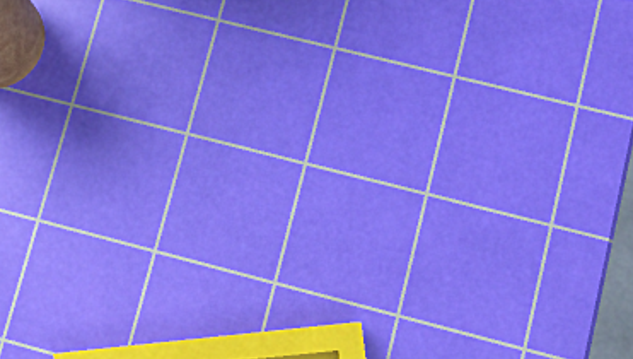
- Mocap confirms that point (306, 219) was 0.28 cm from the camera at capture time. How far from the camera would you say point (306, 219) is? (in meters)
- I think there's been a mix-up: it looks like 0.282 metres, not 0.28 cm.
